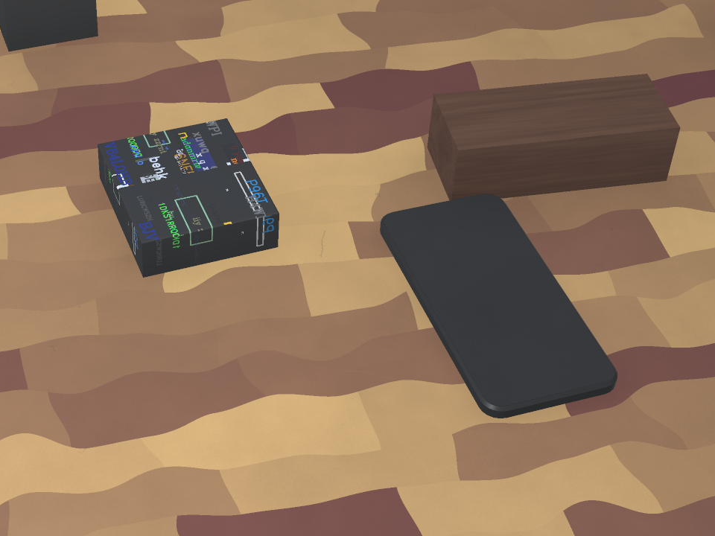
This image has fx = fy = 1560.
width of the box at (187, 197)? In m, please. approximately 0.078 m
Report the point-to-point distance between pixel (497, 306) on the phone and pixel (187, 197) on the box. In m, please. approximately 0.169 m
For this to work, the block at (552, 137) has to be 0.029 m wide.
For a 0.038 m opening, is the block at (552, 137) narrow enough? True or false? false
